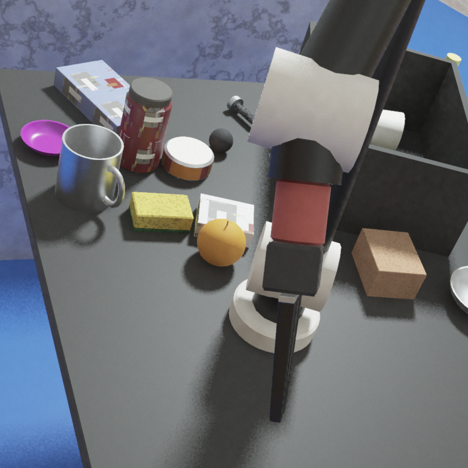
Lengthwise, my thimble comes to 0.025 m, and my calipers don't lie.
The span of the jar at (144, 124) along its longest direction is 0.15 m.
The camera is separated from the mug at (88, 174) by 1.24 m.
